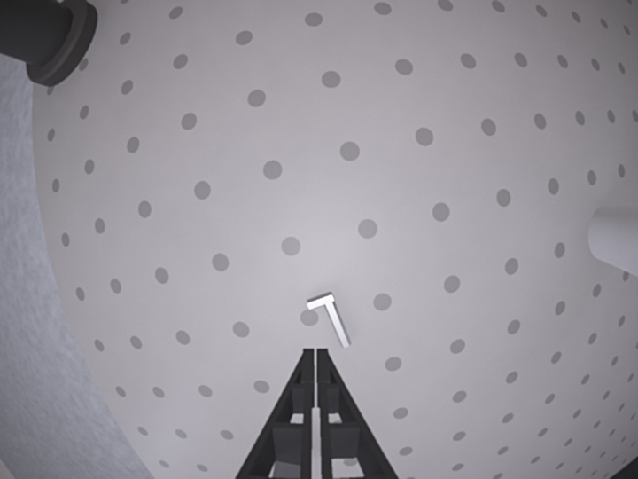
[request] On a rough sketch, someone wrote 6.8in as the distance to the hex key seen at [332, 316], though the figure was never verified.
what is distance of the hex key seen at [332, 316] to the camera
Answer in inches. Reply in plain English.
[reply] The distance from the camera to the hex key seen at [332, 316] is 7.3in.
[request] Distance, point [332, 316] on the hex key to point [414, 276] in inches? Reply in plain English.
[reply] The distance from point [332, 316] on the hex key to point [414, 276] is 2.3in.
